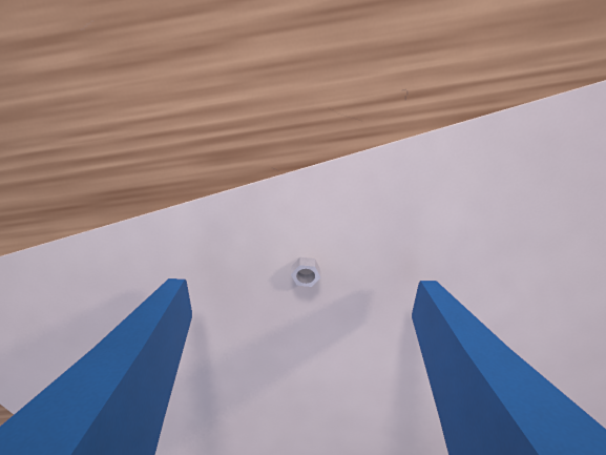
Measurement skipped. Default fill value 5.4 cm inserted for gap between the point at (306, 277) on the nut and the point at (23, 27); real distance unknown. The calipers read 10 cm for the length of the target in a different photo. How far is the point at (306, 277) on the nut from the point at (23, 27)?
Approx. 11.1 cm.

